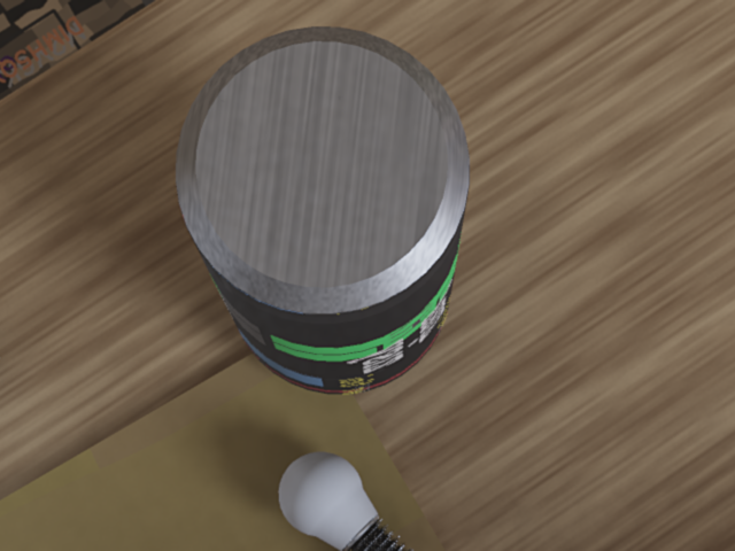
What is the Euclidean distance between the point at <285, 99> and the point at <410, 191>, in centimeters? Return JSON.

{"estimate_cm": 2.8}

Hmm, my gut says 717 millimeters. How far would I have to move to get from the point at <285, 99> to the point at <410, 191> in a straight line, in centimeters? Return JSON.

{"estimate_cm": 2.8}

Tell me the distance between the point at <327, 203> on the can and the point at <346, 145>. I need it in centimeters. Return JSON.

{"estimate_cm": 1.1}

